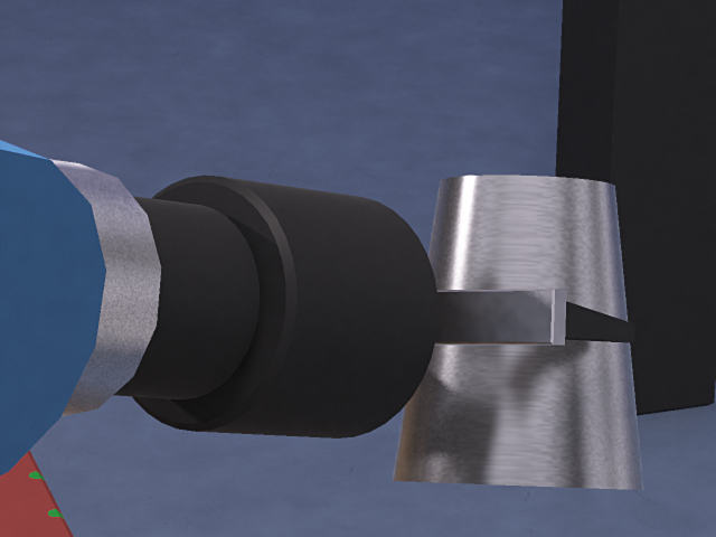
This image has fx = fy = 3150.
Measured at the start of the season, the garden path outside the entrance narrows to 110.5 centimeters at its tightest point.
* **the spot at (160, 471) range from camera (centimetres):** 248.5
